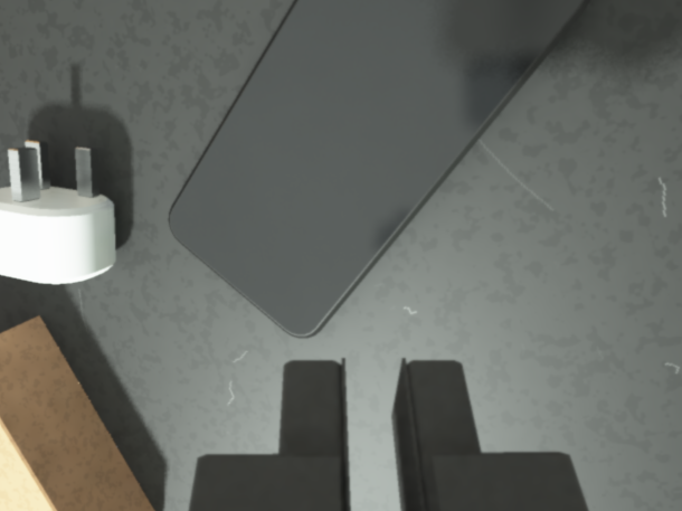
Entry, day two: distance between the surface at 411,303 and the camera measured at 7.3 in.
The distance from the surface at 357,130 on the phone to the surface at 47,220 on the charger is 4.1 in.
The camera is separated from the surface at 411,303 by 7.3 in.
